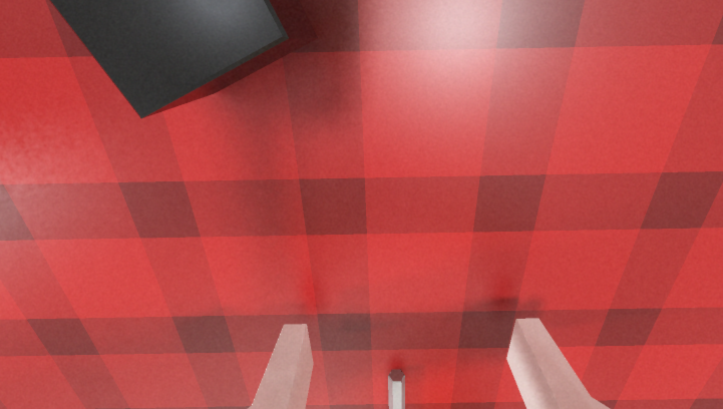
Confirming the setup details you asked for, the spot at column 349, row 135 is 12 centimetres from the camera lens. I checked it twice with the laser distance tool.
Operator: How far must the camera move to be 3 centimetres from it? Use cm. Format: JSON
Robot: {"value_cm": 9}
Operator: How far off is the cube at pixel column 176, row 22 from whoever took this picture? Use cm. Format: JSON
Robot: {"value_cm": 7}
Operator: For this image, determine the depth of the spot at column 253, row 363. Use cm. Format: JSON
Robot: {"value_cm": 17.7}
